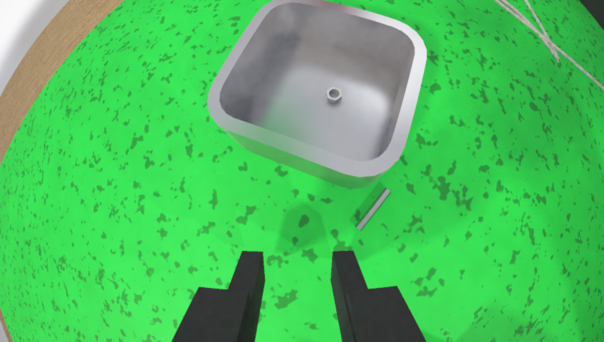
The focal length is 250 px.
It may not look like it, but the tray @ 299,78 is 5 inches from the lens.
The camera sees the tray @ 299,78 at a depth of 5 inches.
